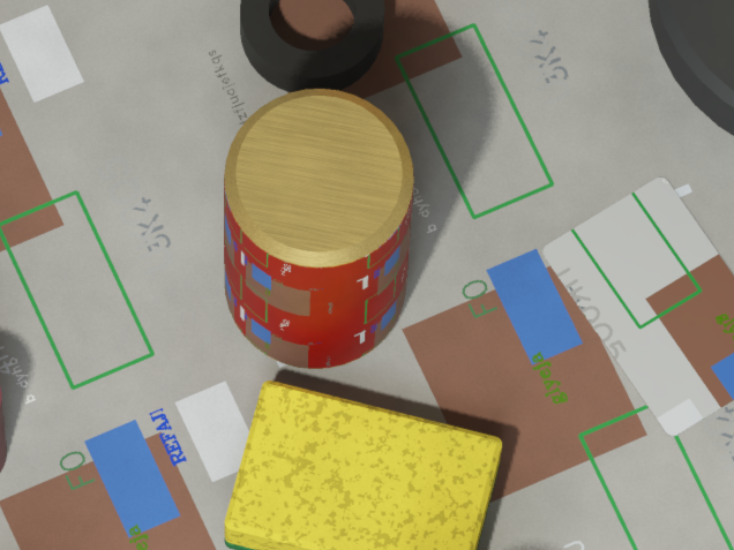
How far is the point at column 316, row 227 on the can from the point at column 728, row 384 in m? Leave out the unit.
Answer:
0.19
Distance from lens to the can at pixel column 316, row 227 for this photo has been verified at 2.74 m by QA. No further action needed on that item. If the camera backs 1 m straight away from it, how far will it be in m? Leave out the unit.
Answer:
3.74
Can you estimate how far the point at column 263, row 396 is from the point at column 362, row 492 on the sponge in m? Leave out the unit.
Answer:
0.05
